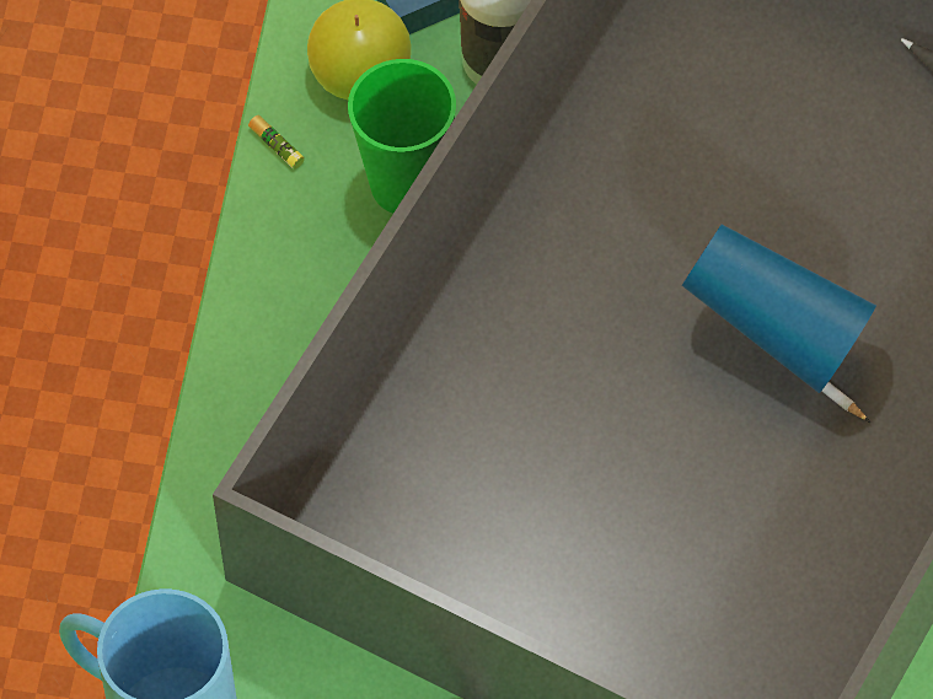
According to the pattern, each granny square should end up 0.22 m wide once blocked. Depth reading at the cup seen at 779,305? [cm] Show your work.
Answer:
Real size: about 11.0 cm
Endpoints: (701, 254), (848, 350)
Apparent size = sqrt((848 - 701)^2 + (350 - 254)^2) = 176 px
Focal length: about 5010 px
Distance from the camera = focal length * real size / apparent size = 5010 * 11.0 / 176 = 313.1 cm
